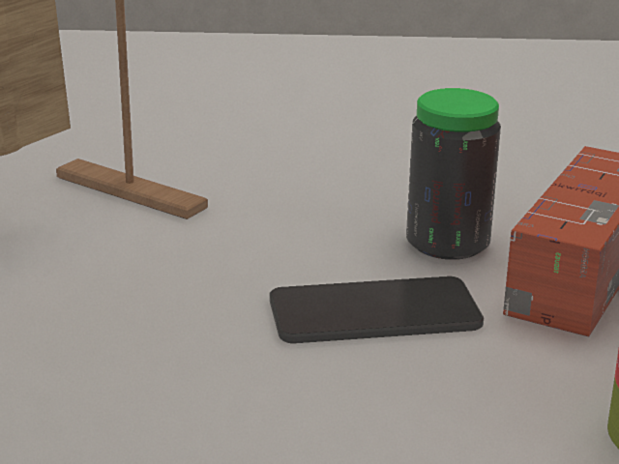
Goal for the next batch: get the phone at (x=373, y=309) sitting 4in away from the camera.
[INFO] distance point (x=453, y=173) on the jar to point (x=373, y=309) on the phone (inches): 5.4
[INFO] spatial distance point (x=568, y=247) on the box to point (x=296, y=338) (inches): 8.3
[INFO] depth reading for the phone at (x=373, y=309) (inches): 36.3
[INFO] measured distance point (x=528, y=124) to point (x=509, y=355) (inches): 18.8
